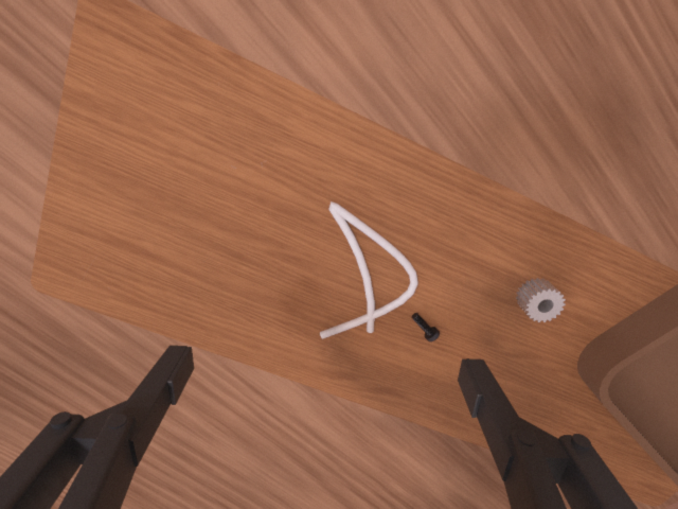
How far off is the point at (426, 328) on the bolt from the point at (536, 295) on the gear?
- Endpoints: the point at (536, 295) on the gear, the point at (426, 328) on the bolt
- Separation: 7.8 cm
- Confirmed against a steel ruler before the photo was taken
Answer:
You said it's 7.8 cm.
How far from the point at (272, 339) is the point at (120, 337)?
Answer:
I get 11.6 cm.
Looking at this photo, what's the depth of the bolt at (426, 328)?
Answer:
The depth is 28.9 cm.
